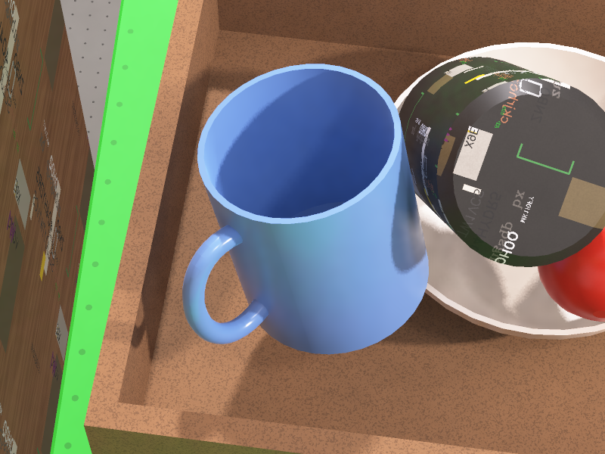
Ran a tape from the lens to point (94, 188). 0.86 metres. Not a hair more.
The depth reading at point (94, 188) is 0.86 metres.
